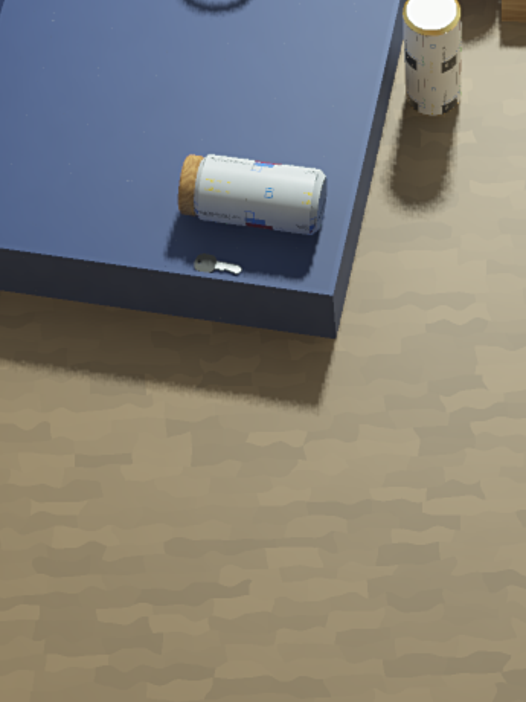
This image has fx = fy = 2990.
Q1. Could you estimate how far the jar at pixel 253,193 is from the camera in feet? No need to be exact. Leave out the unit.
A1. 9

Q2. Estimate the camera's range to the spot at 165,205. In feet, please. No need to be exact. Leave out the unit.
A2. 9

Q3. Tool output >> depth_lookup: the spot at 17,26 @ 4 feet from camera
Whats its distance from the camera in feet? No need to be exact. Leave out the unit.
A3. 4

